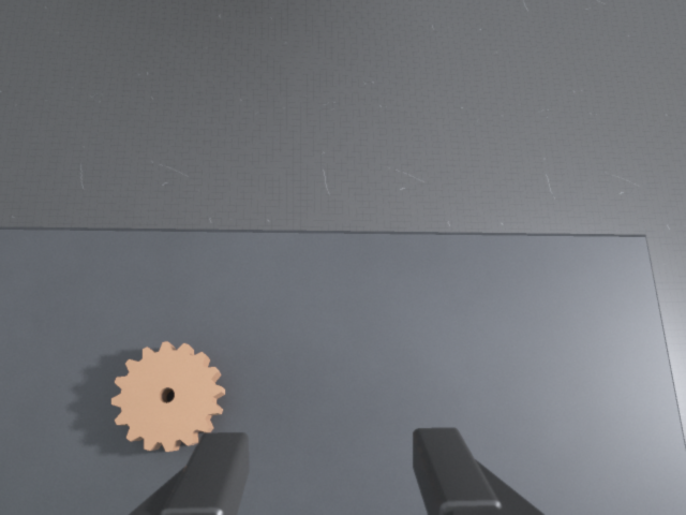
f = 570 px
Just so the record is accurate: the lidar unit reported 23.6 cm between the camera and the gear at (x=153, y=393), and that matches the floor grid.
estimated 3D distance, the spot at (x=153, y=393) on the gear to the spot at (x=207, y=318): 4.2 cm
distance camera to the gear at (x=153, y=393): 23.6 cm
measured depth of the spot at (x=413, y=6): 117.9 cm
